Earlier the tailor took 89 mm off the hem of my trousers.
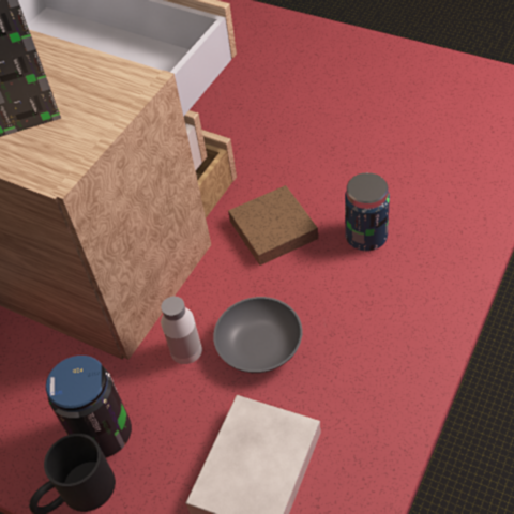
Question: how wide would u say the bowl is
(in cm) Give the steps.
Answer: Distance ≈ 116.2 cm
Edges: (214, 334), (301, 334)
Size in pixels = 301 - 214 = 87 px
Focal length ≈ 840 px
Real size = distance * size in pixels / focal length = 116.2 * 87 / 840 = 12.0 cm
